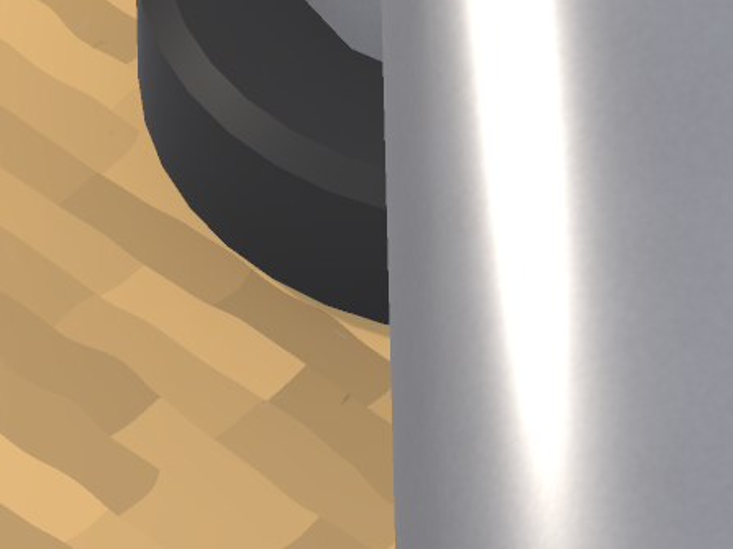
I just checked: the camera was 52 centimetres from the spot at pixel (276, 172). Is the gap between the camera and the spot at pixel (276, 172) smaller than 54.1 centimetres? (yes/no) yes
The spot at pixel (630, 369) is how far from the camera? approx. 26.7 centimetres
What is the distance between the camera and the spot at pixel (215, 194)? approx. 53.6 centimetres
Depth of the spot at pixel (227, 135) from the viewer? approx. 52.3 centimetres
